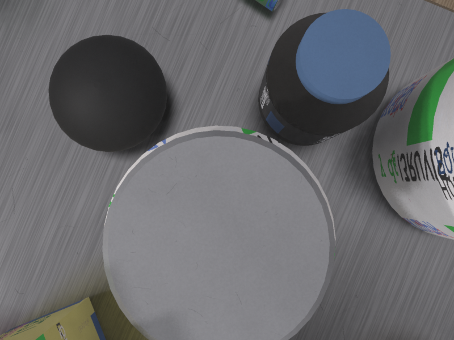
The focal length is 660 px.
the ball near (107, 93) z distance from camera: 11in
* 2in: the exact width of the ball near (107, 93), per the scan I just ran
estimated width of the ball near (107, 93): 2in
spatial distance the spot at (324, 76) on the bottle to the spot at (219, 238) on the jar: 2.5in
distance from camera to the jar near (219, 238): 7.8in
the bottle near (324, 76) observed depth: 8.4in
